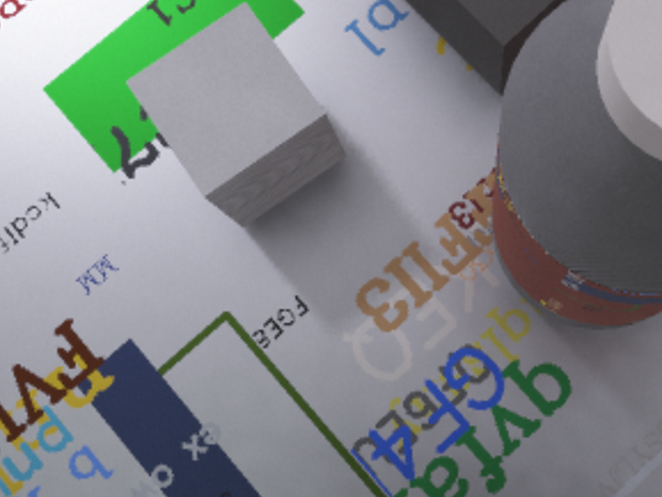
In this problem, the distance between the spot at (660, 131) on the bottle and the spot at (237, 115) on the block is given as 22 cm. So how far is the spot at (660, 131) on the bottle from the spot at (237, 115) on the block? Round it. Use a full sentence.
The Euclidean distance from the spot at (660, 131) on the bottle to the spot at (237, 115) on the block measures 22 cm.
